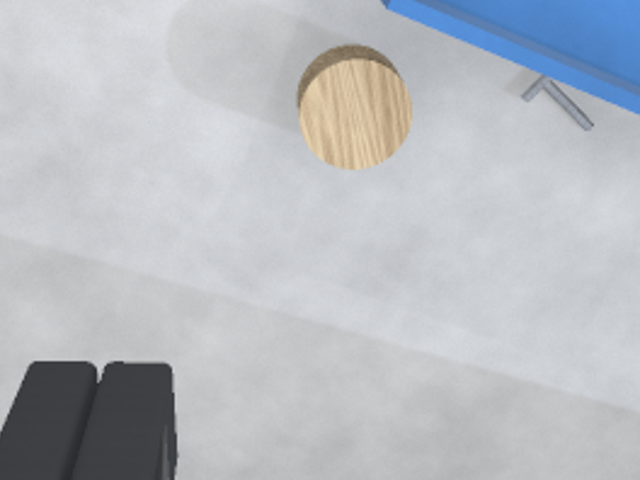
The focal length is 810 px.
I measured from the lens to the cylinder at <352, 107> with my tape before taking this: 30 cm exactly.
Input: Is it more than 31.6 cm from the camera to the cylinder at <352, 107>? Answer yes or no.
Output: No
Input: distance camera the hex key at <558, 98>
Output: 32.4 cm
